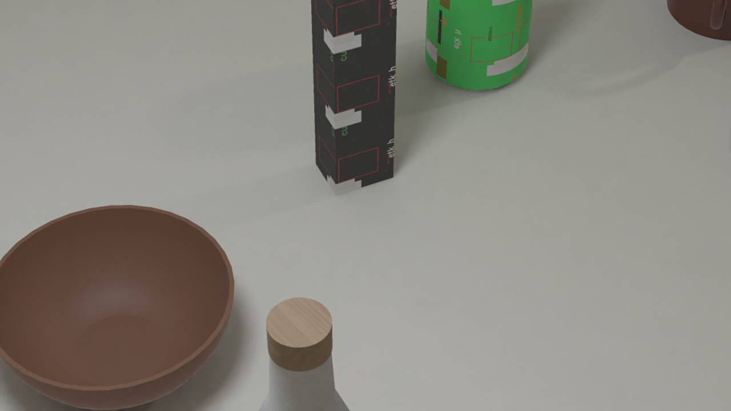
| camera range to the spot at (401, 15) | 1.22 m |
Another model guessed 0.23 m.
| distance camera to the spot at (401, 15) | 1.22 m |
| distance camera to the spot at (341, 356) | 0.96 m |
